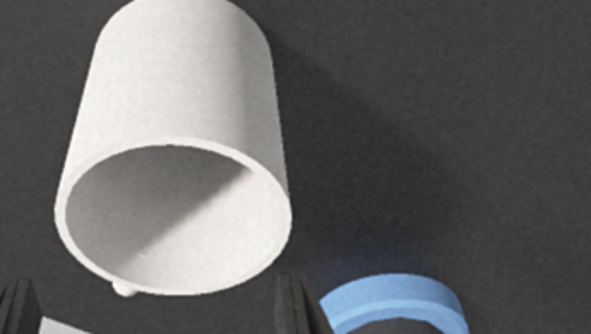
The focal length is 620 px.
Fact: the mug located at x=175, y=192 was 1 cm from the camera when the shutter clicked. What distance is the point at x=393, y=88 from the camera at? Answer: 27.6 cm
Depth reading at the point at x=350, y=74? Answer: 26.8 cm
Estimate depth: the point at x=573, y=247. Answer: 36.3 cm
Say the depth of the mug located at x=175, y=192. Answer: That 1 cm doesn't fit this picture. I'd estimate 25.2 cm.
